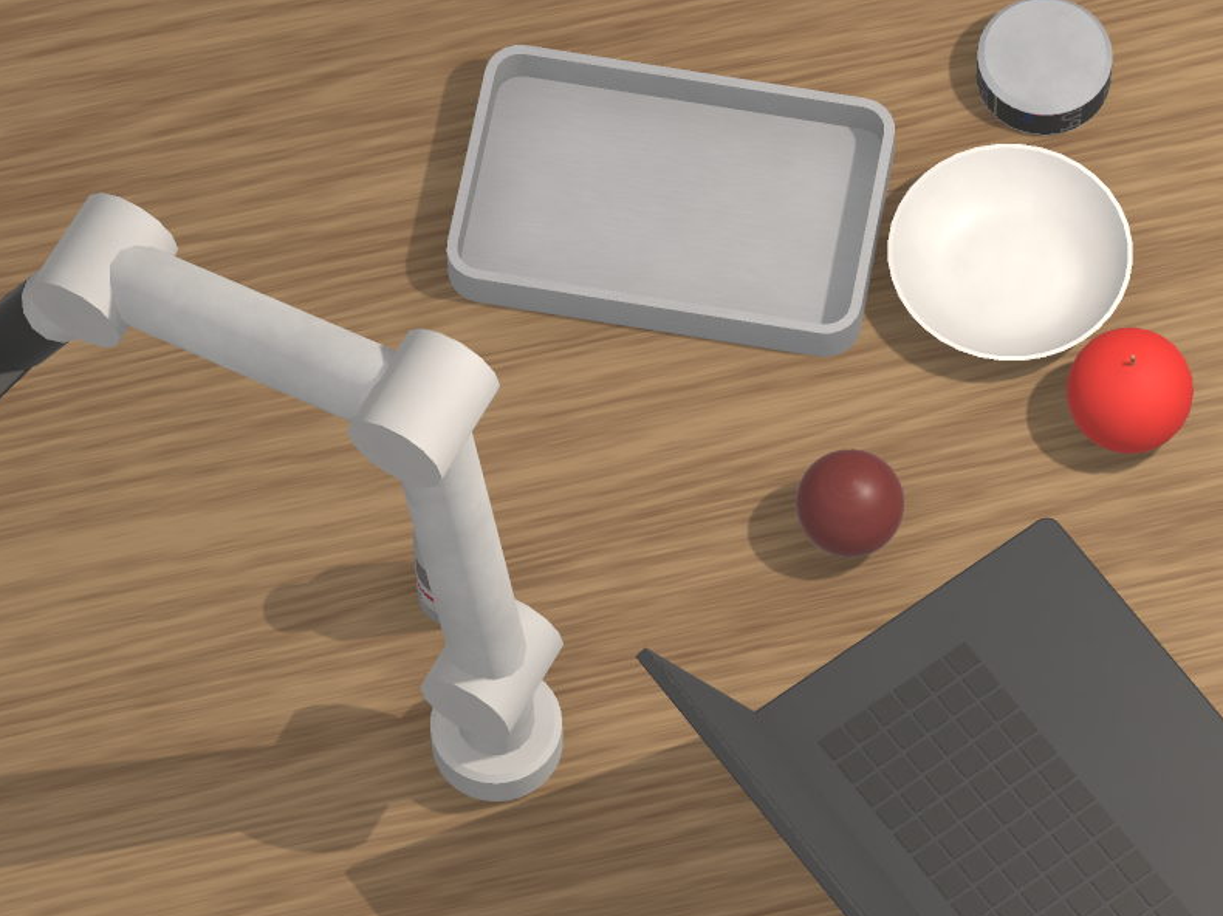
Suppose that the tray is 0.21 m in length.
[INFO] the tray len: 0.21 m
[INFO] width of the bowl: 0.12 m
